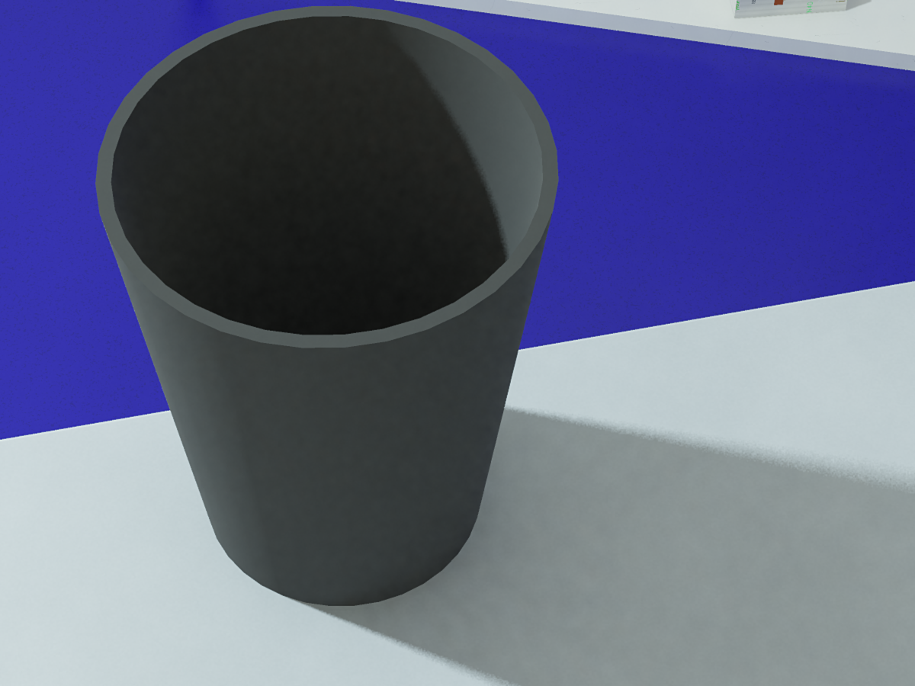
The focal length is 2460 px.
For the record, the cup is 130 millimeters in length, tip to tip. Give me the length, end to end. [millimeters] 130 millimeters
